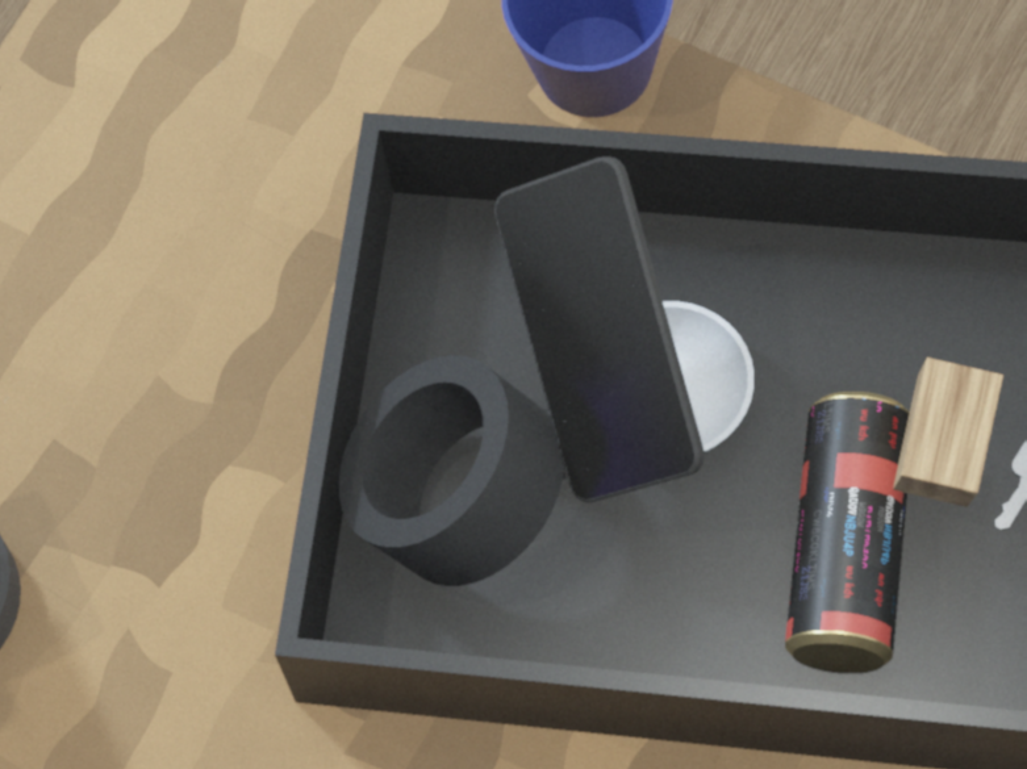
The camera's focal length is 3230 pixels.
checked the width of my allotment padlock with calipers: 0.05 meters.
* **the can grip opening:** 0.05 meters.
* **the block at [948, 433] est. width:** 0.04 meters.
